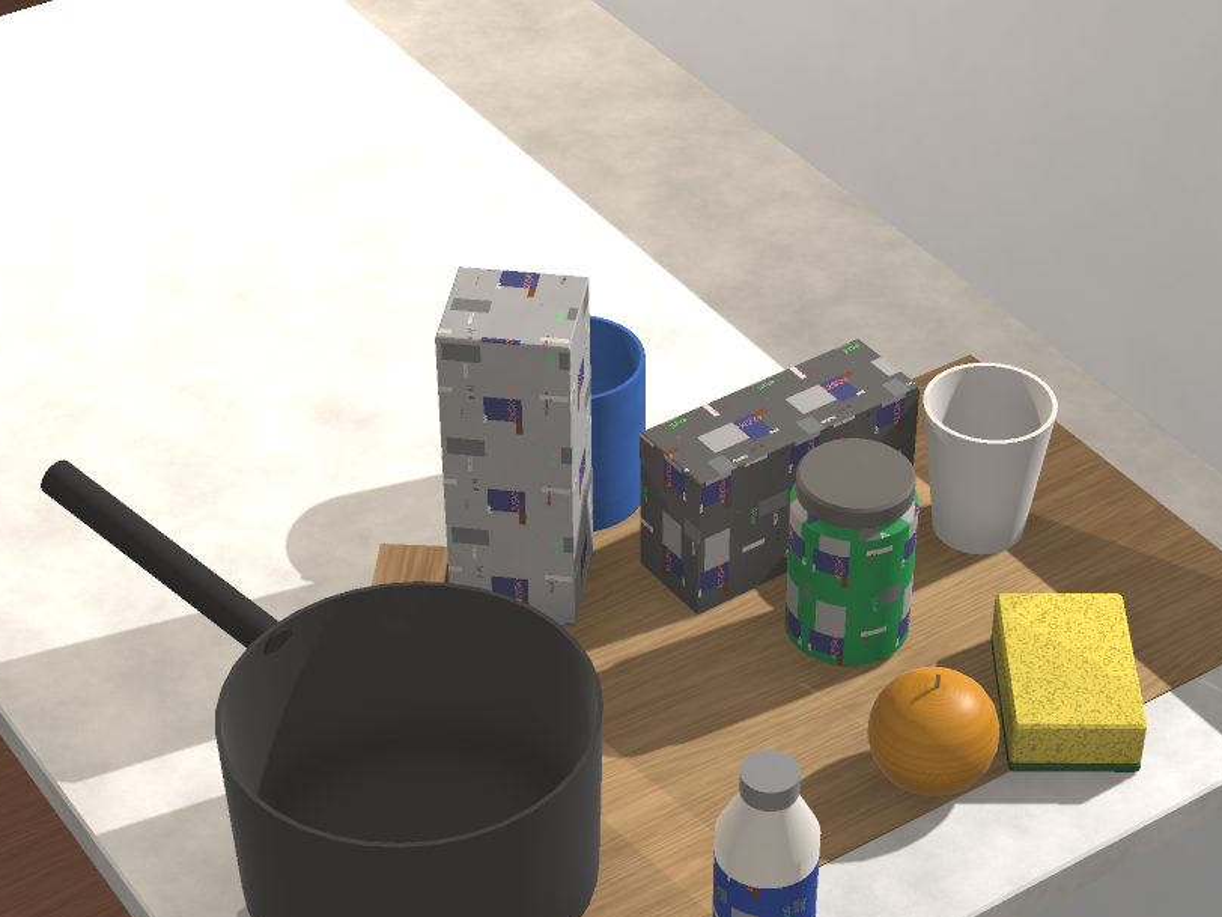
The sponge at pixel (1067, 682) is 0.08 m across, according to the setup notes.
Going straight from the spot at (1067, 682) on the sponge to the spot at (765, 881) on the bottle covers 0.28 m.
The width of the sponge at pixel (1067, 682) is 0.08 m.
